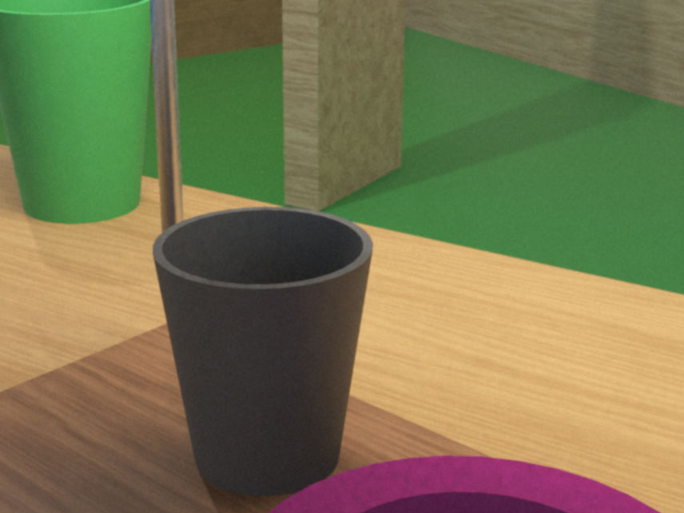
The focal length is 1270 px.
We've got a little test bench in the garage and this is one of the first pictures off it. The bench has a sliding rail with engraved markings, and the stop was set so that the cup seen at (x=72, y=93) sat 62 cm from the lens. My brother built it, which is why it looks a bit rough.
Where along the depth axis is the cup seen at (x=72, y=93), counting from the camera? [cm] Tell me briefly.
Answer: Depth: 62 cm.
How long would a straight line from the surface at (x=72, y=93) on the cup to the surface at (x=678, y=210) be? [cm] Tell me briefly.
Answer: I get 215.4 cm.
